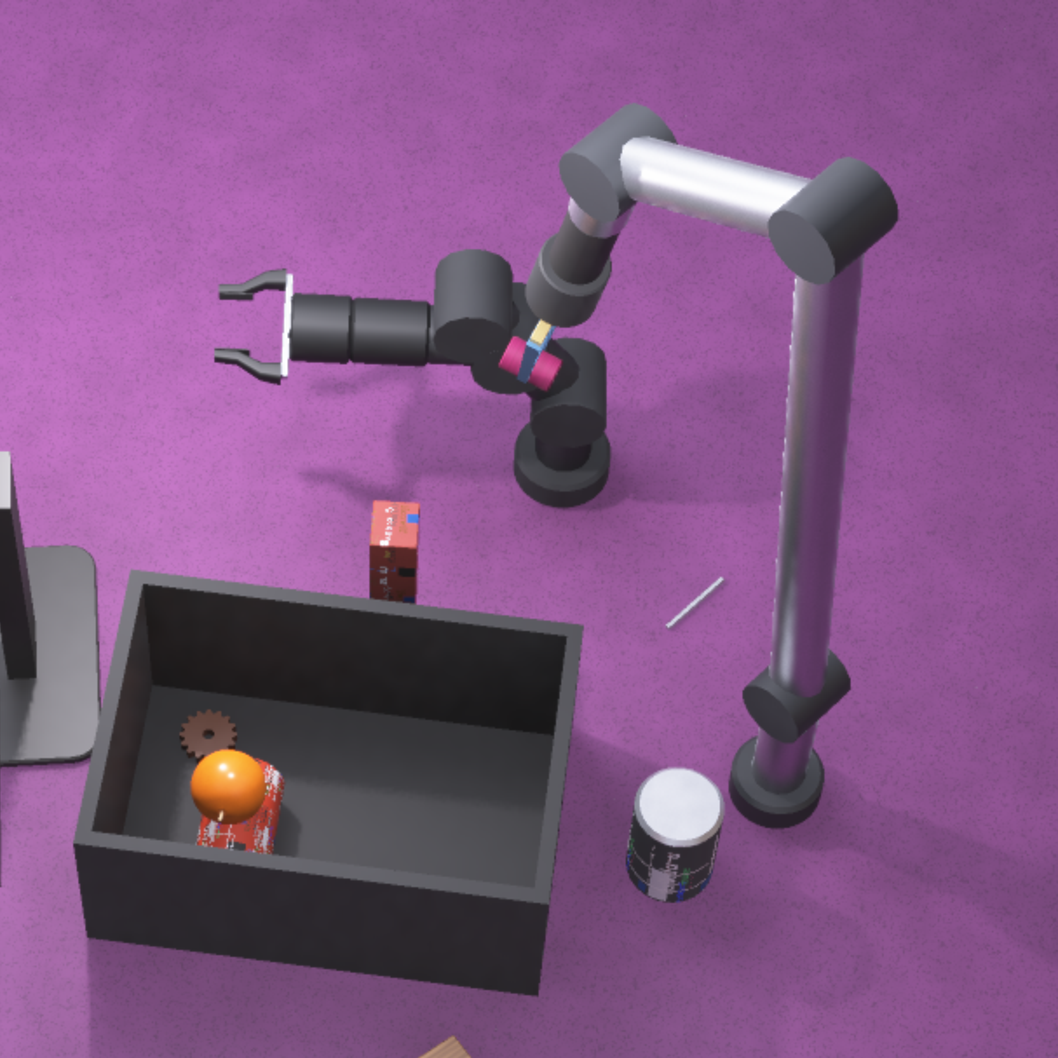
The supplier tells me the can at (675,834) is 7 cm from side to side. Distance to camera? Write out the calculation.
Real size ~ 7.0 cm (from the question)
Edges: (631, 826), (717, 843)
Size in the image = sqrt((717 - 631)**2 + (843 - 826)**2) = 88 px
Focal length ~ 3410 px
Depth = focal length * real size / size in the image = 3410 * 7.0 / 88 = 271.2 cm
